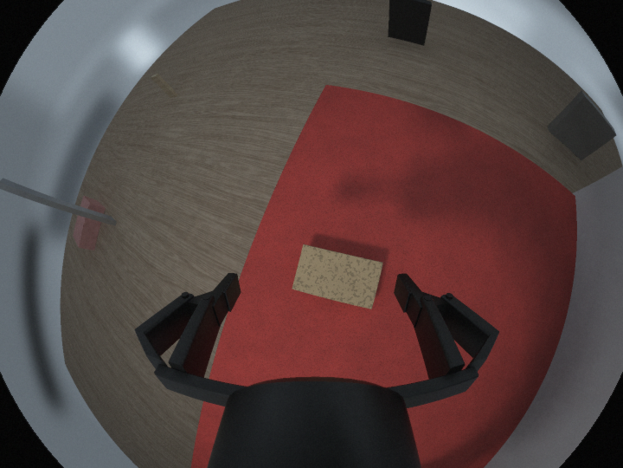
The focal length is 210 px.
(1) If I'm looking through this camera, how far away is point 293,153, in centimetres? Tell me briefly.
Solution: 37.3 cm from the camera.
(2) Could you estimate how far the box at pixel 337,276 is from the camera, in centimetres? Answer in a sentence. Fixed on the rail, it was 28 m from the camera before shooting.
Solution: 28 m can't be right. It looks like about 28.1 cm.
